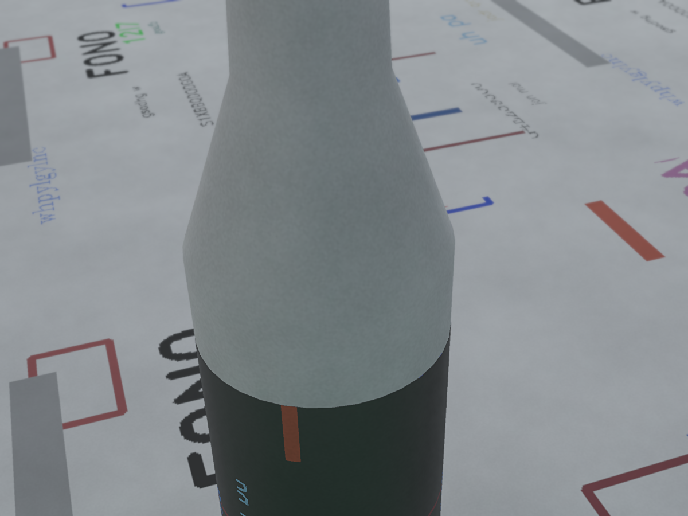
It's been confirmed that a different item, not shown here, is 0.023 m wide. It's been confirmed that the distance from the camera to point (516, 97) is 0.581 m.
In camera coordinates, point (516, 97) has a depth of 0.581 m.
